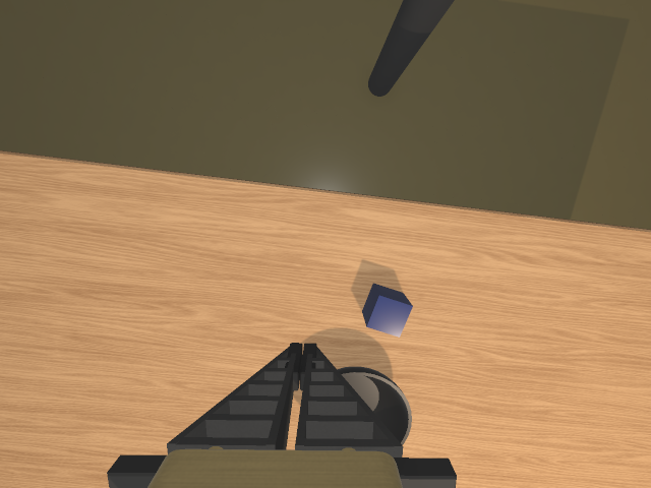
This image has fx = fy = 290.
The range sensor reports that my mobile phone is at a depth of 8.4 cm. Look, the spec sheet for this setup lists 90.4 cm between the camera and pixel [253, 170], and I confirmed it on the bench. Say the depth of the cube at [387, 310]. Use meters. 0.191 m
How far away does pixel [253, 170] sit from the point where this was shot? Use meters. 0.904 m
